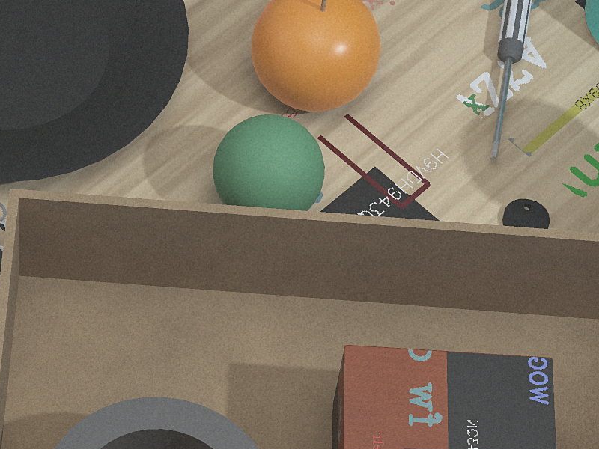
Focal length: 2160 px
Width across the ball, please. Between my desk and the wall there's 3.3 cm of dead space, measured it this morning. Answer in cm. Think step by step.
Depth ≈ 108.3 cm
Endpoints: (214, 157), (324, 165)
Size in the image = √((324 − 214)² + (165 − 157)²) = 110 px
Actual size = depth × size in the image ÷ focal length = 108.3 × 110 ÷ 2160 = 5.5 cm
